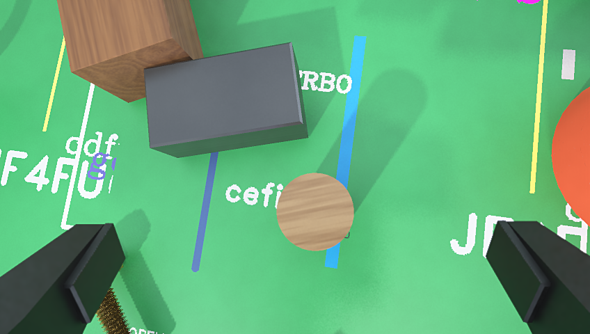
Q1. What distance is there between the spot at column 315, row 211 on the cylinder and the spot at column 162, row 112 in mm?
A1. 90 mm

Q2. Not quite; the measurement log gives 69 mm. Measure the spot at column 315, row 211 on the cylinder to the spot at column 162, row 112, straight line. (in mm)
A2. 69 mm

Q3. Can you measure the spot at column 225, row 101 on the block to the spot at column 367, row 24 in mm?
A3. 70 mm

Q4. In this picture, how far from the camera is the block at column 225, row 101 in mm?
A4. 131 mm

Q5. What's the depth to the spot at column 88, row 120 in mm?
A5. 164 mm

